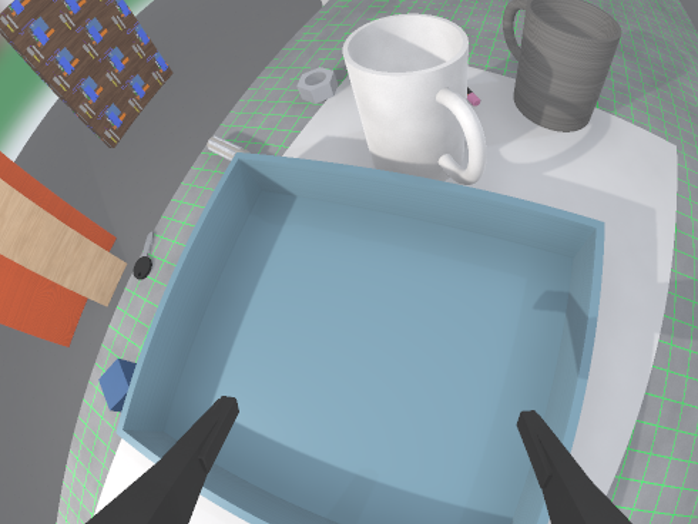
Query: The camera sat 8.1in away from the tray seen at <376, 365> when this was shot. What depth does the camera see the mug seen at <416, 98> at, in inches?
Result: 7in.
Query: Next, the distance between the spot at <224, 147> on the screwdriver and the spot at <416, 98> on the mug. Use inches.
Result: 7.5in.
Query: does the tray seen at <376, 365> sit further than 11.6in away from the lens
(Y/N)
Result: N.
